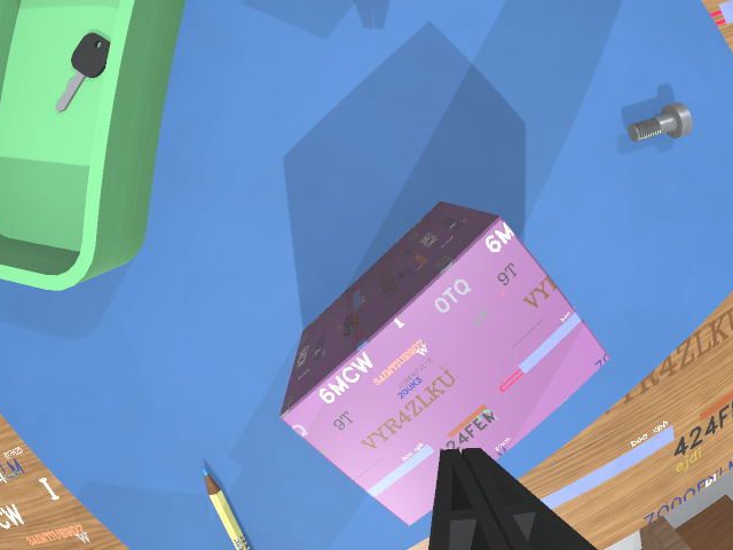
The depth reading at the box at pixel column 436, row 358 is 152 mm.
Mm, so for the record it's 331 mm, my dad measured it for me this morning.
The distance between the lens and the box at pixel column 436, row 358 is 331 mm.
